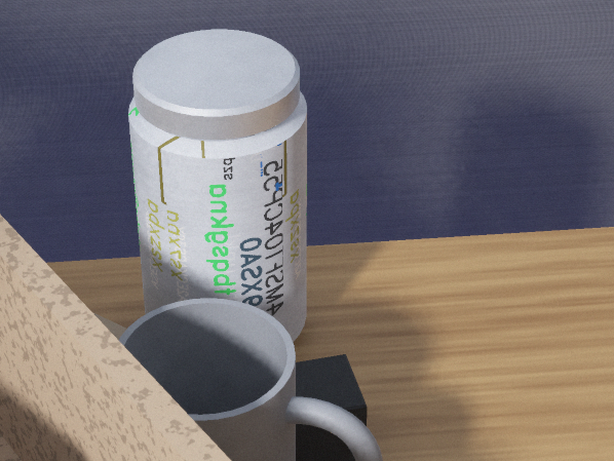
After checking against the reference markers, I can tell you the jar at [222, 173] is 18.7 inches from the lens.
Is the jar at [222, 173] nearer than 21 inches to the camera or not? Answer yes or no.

Yes.

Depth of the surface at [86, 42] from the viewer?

33.7 inches.

